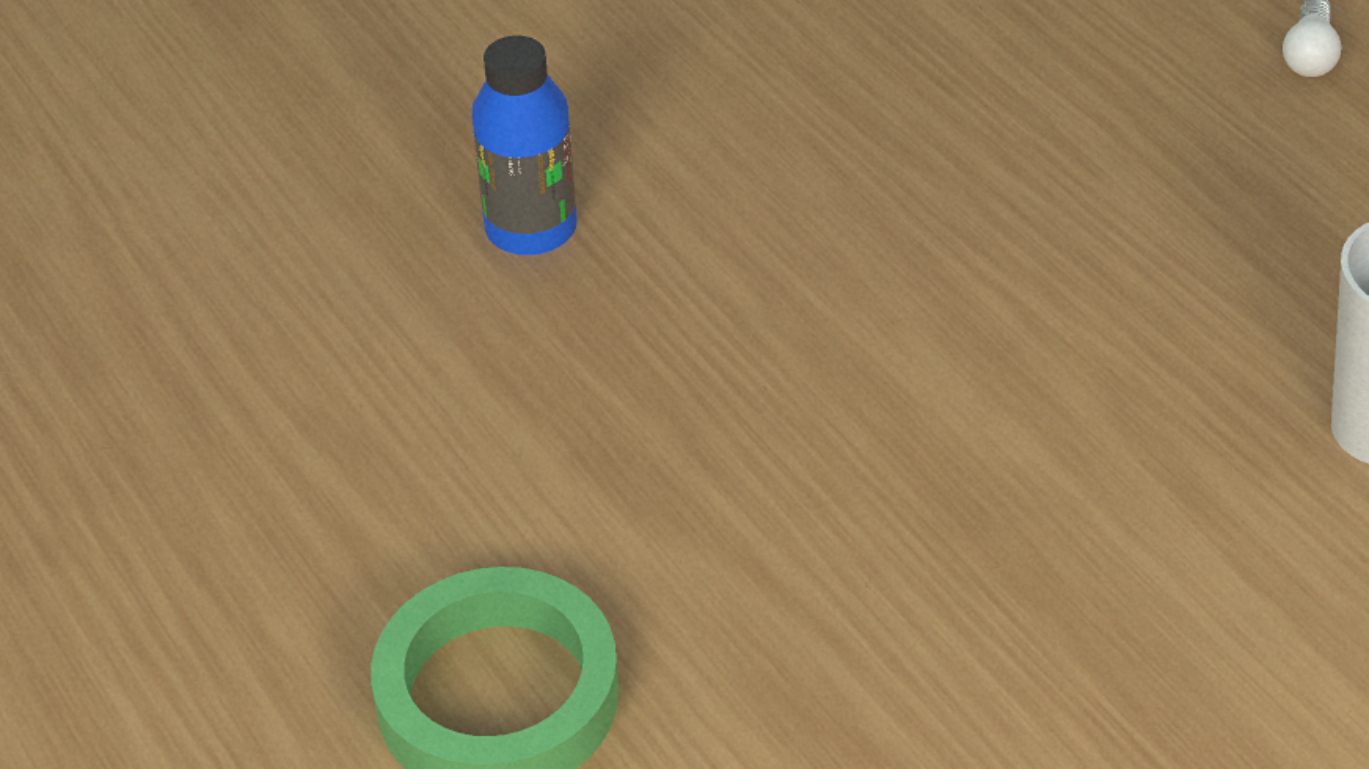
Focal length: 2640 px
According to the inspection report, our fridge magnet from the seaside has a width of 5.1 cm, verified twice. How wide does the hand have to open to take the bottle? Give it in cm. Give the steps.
Depth ≈ 129.5 cm
Edge pixels: (476, 149), (570, 141)
Span in the image = √((570 - 476)² + (149 - 141)²) = 94 px
Actual span = depth × span in the image / focal length = 129.5 × 94 / 2640 = 4.6 cm
